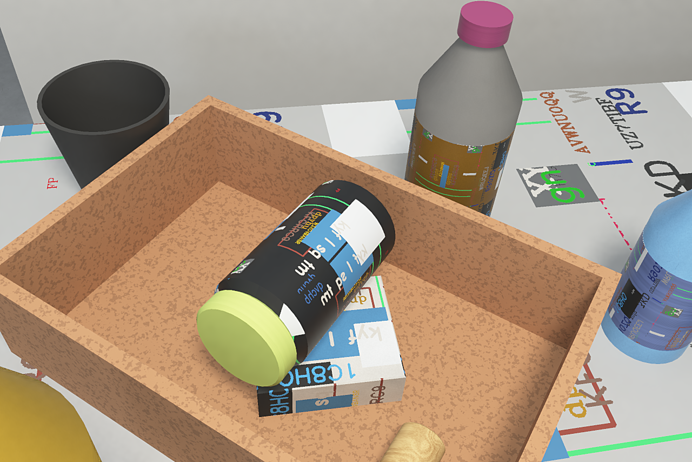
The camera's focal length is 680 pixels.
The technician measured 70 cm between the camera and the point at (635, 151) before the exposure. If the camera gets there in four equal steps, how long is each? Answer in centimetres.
It works out to 17.5 cm.

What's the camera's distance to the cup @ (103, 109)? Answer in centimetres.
60.7 cm from the camera.

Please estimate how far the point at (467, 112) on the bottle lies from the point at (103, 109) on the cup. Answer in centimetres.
32.7 cm

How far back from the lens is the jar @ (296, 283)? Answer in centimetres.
The camera is 42.4 cm from the jar @ (296, 283).

